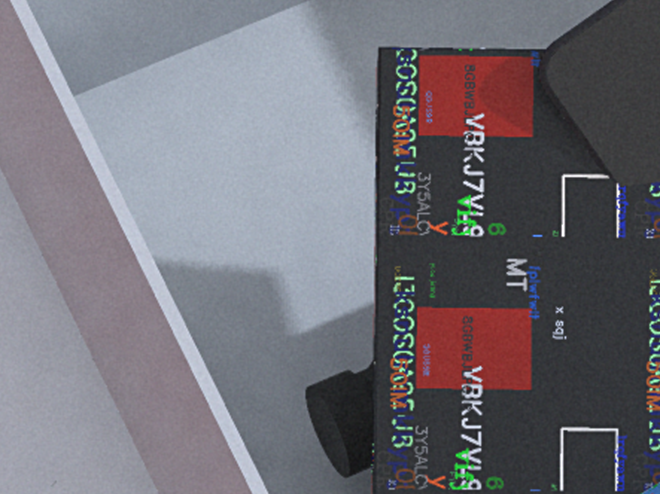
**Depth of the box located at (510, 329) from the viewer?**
1.68 m

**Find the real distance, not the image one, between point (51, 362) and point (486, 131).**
0.17 m

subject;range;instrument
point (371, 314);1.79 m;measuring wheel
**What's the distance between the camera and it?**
1.79 m

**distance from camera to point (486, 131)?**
1.69 m

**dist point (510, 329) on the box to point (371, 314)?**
0.12 m

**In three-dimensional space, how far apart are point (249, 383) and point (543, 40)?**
0.15 m

